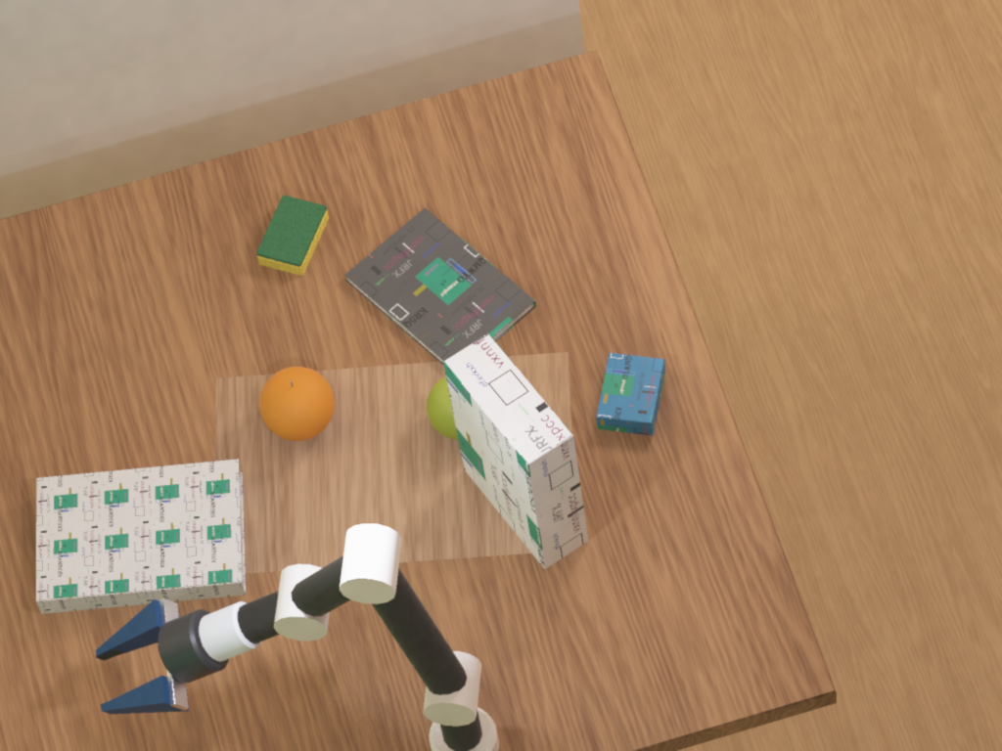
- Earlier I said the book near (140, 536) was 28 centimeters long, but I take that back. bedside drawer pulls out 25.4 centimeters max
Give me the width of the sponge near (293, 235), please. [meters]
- 0.06 m.
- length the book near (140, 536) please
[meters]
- 0.23 m.
